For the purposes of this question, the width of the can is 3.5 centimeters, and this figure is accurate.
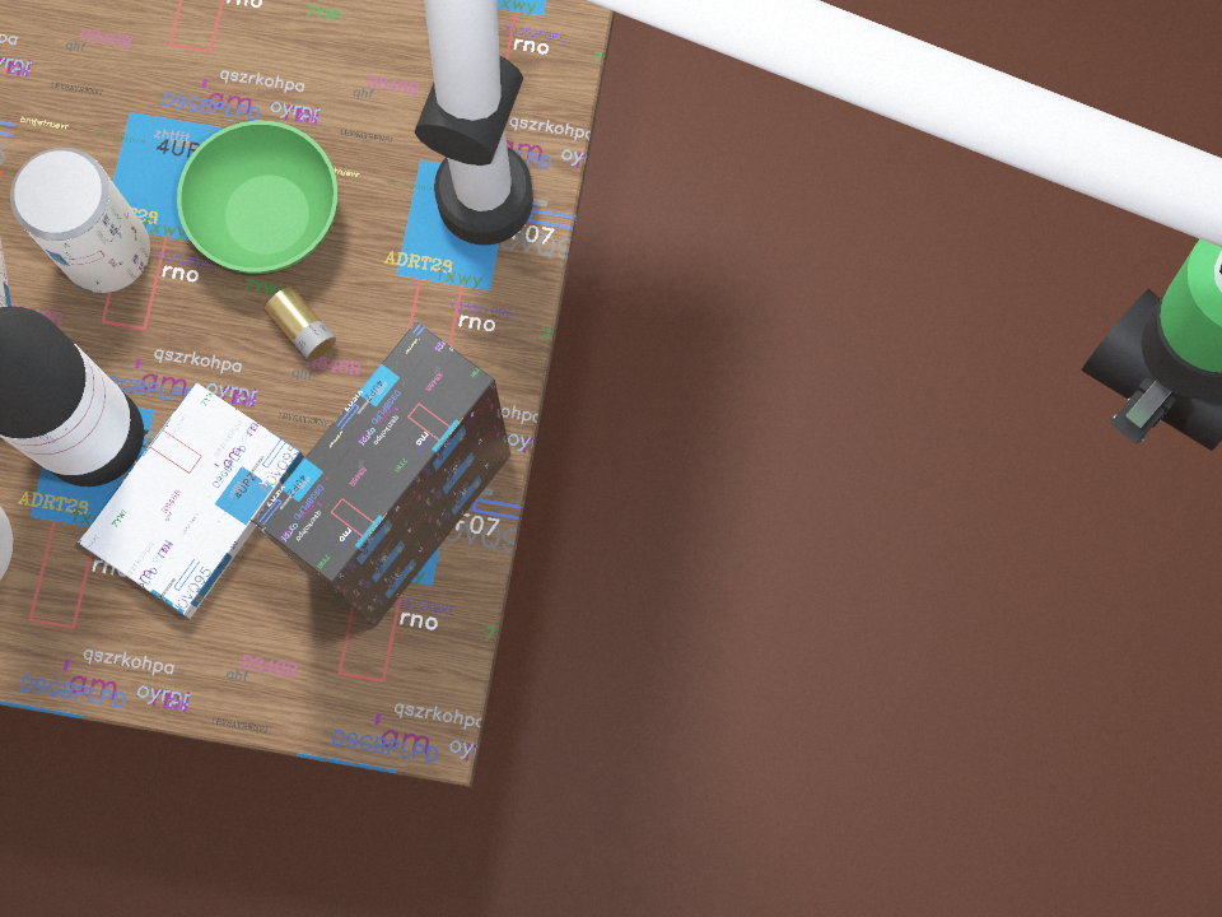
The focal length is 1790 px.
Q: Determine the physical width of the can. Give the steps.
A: Physical span ~ 3.5 cm (as stated)
There's nothing to calculate: the width is 3.5 cm.
